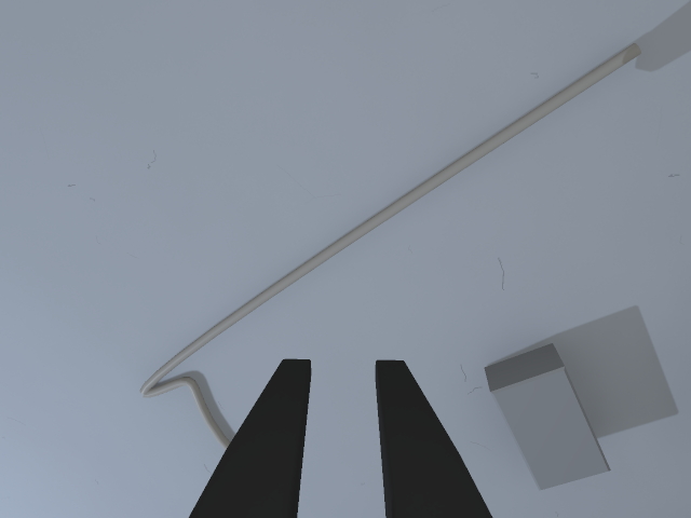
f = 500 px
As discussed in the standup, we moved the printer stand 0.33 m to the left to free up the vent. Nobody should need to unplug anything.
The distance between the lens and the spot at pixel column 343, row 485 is 0.227 m.
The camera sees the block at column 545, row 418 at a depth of 0.181 m.
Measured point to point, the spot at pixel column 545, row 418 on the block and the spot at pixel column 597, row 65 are 0.121 m apart.
